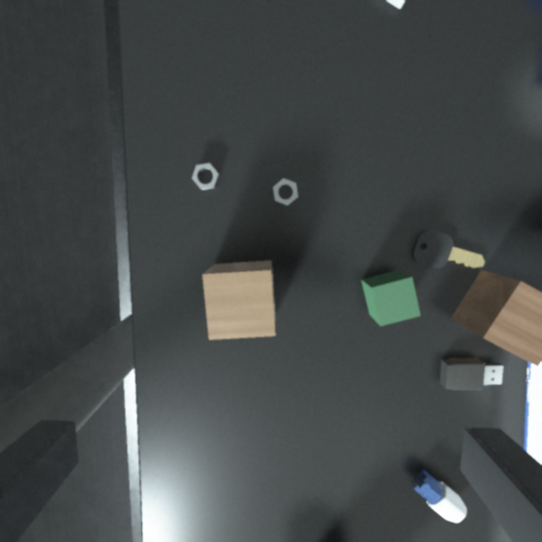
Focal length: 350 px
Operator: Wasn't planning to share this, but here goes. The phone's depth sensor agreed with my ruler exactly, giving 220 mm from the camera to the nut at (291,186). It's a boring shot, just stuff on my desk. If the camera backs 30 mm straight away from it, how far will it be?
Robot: 250 mm
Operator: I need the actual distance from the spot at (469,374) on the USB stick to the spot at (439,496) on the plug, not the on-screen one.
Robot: 93 mm
